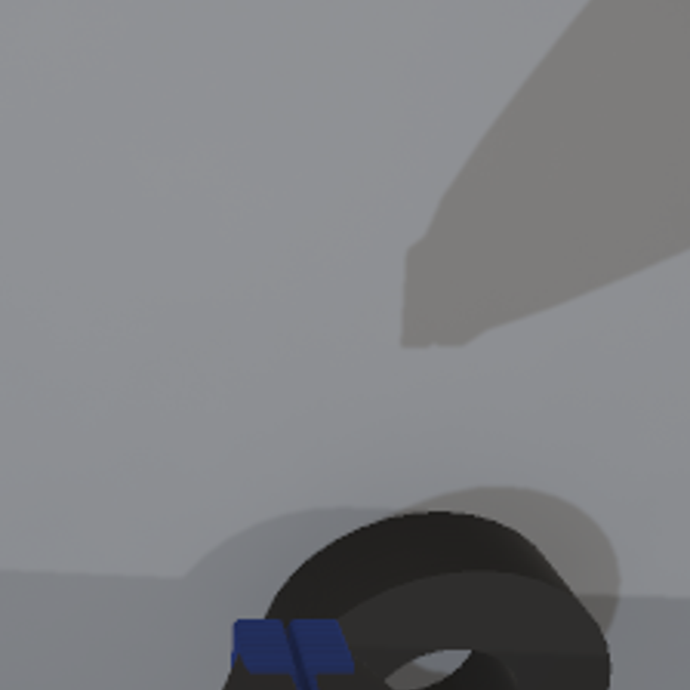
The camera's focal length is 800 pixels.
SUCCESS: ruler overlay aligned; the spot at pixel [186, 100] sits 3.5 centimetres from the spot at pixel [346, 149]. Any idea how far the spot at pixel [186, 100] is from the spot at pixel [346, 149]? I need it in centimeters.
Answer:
3.5 centimetres
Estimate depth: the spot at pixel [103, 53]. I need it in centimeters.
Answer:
14.7 centimetres
